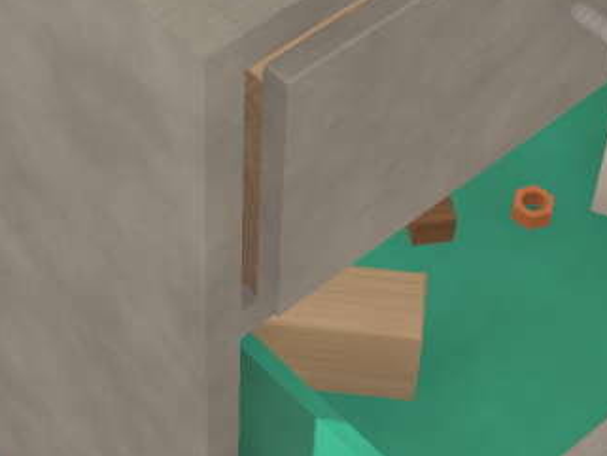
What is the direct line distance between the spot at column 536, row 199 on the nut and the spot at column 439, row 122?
0.25 metres
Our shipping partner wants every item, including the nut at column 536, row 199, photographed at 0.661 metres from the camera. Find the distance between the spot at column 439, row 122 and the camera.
0.702 metres
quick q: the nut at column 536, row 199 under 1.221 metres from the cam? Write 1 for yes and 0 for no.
1
